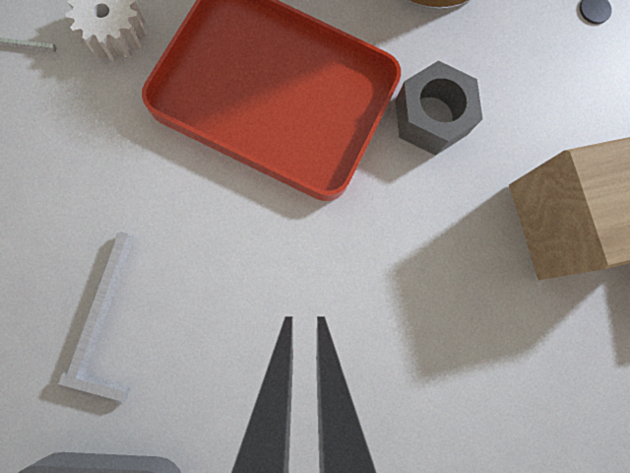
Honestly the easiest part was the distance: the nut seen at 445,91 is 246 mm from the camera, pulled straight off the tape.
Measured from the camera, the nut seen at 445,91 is 246 mm away.
